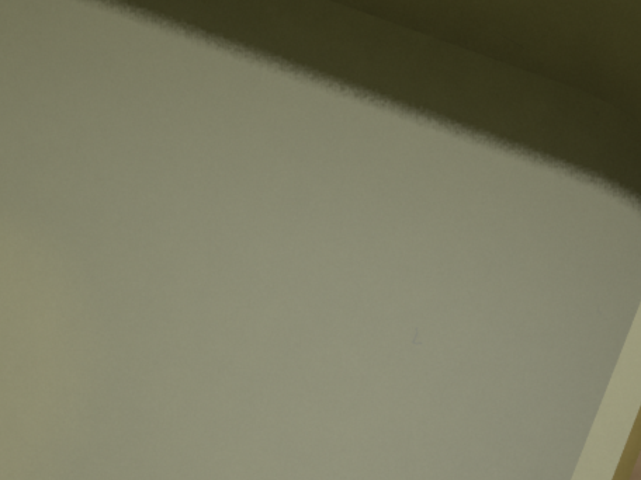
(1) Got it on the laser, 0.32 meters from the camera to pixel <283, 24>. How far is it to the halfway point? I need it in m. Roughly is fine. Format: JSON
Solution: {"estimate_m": 0.16}
